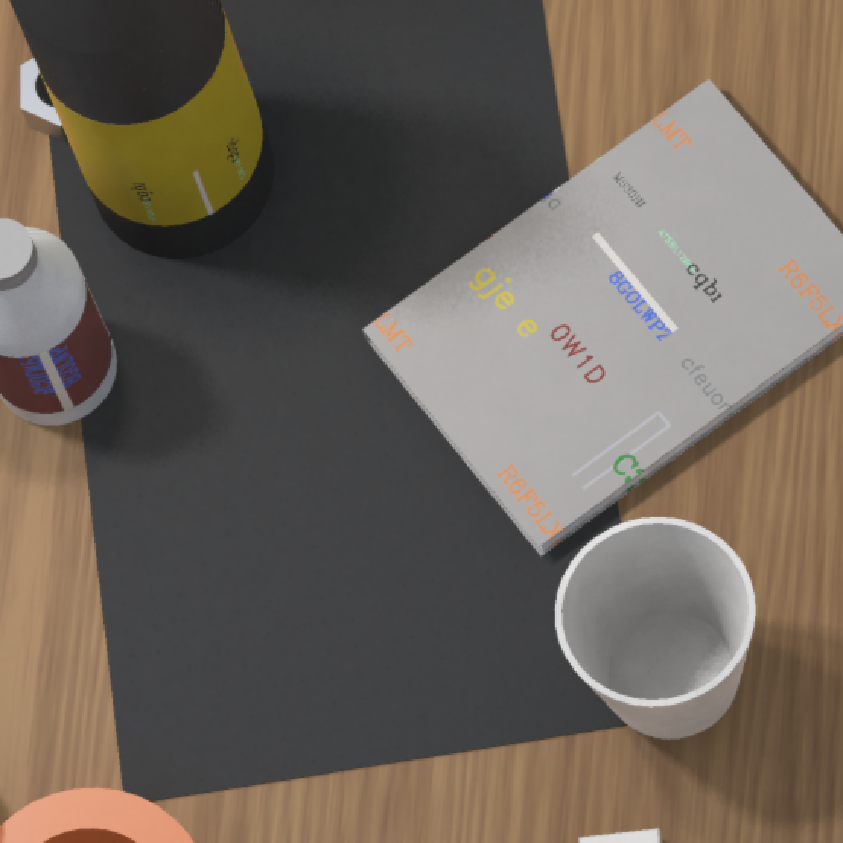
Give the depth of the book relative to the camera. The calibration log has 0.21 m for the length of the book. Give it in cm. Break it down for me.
True size: about 21.0 cm, as given
Edges: (450, 444), (801, 187)
Size in the image = sqrt((801 - 450)^2 + (444 - 187)^2) = 435 px
Focal length: about 6240 px
Depth = focal length * true size / size in the image = 6240 * 21.0 / 435 = 301.2 cm
